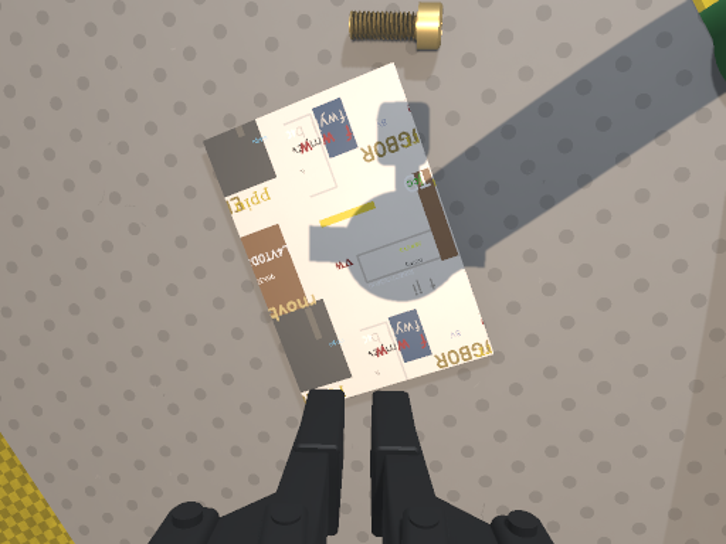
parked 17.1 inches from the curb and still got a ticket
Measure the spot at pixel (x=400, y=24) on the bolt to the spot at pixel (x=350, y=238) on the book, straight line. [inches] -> 6.2 inches
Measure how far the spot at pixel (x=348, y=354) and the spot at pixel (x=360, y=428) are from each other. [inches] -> 2.8 inches
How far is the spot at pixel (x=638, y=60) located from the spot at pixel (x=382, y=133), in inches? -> 7.4 inches
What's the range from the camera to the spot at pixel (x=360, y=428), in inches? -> 18.1 inches
